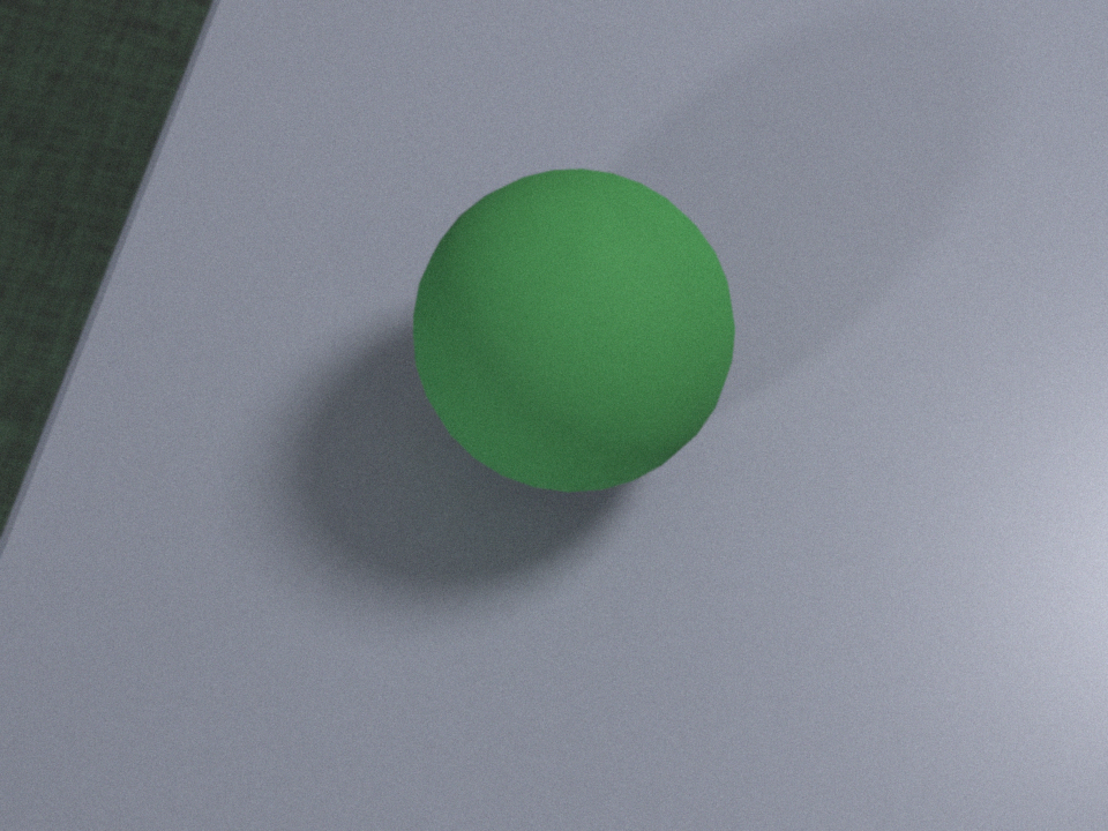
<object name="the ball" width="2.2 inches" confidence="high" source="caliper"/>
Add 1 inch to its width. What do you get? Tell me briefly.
That would be 3.2 inches.
